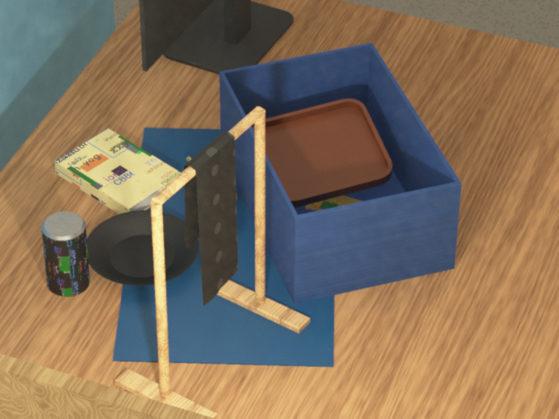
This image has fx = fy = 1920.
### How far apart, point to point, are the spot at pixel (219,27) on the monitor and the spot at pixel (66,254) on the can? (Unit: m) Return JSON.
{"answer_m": 0.74}

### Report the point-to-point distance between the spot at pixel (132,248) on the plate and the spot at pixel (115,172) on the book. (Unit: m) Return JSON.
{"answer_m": 0.17}

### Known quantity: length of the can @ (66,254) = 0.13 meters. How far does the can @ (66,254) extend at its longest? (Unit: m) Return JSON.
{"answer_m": 0.13}

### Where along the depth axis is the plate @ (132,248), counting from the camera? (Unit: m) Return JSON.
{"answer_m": 2.92}

